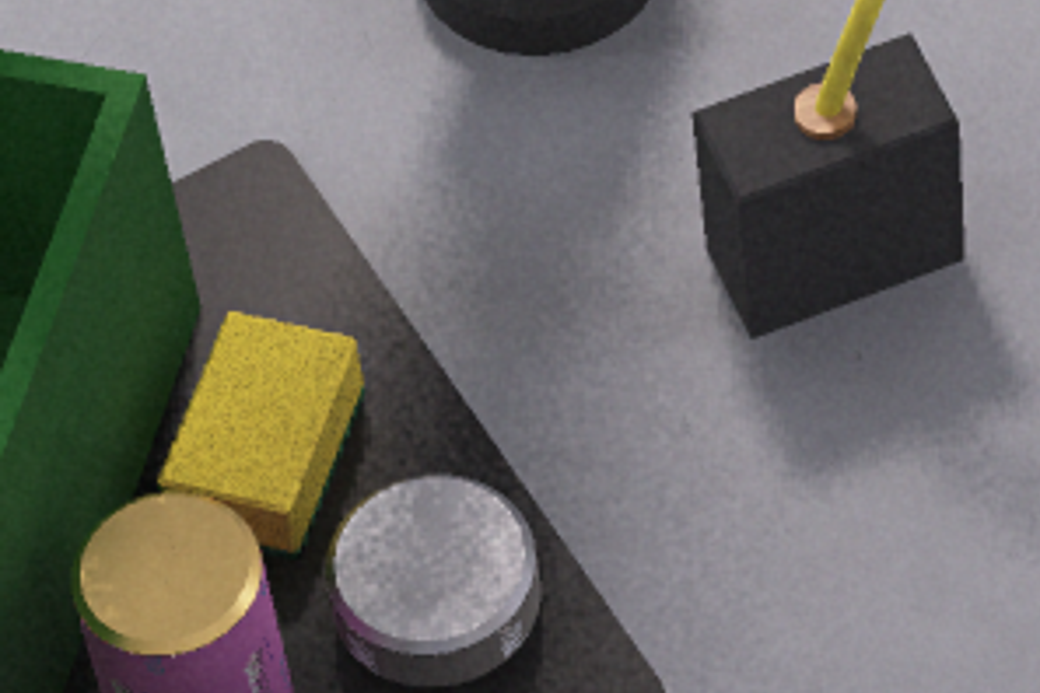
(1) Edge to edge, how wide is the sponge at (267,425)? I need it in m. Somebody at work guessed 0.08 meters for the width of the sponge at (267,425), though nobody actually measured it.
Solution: The sponge at (267,425): about 0.06 meters.
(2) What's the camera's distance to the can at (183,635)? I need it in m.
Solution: The can at (183,635) sits about 2.22 meters away.
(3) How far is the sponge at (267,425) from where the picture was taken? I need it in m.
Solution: Depth: 2.36 meters.
